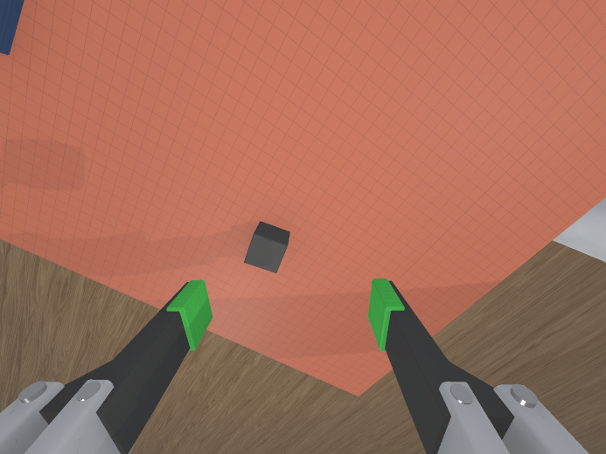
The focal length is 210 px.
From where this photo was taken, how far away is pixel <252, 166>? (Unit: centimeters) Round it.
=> 18
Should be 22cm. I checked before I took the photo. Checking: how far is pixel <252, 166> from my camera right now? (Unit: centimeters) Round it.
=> 22
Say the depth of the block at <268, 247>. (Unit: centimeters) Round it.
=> 22
